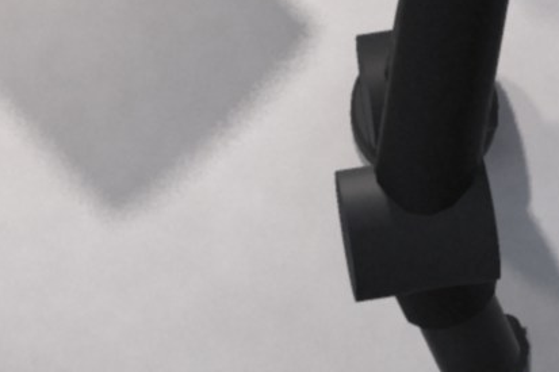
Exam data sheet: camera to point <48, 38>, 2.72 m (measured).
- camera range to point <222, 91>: 2.71 m
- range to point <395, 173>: 2.21 m
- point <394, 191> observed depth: 2.21 m
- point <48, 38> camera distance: 2.72 m
